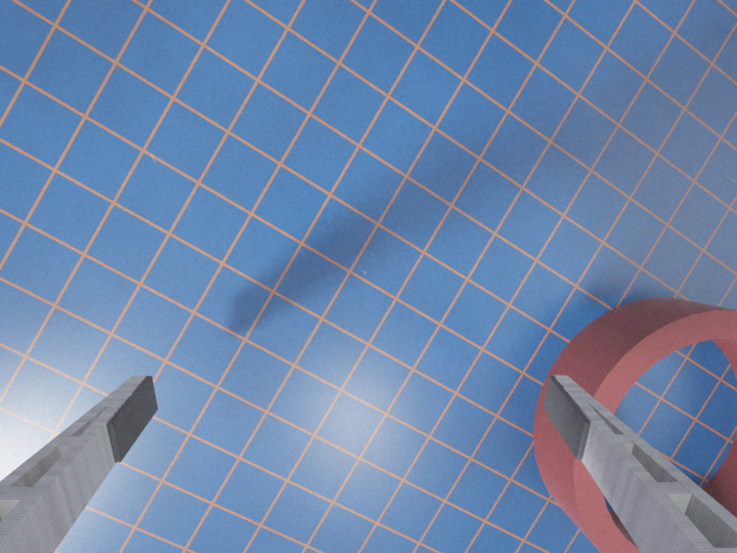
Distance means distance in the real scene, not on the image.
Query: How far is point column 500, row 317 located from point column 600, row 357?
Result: 33mm.
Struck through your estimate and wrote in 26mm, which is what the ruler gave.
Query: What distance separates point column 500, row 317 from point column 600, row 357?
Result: 26mm.
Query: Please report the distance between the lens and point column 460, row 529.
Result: 122mm.
